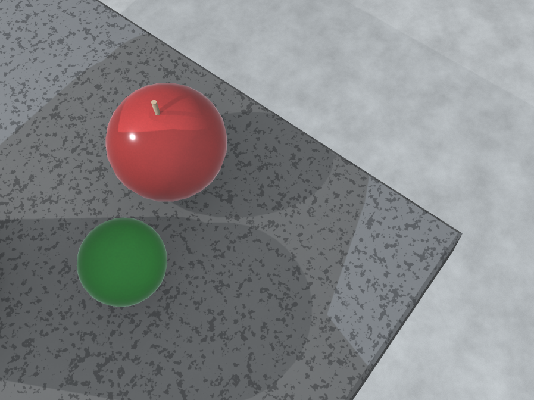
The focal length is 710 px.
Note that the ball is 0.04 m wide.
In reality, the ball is 0.04 m wide.
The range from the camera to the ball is 0.32 m.
